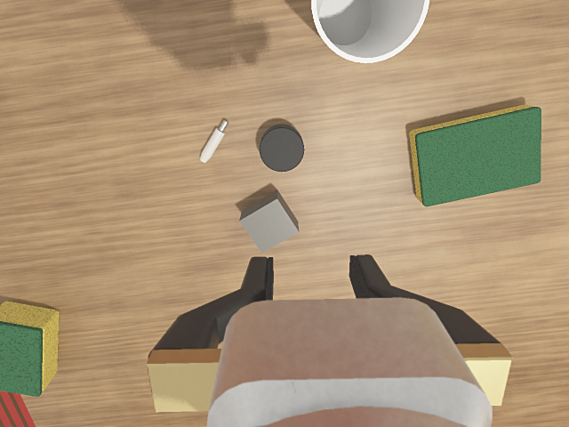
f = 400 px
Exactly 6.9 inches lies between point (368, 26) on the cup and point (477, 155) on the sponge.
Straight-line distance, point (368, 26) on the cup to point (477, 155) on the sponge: 6.9 inches.
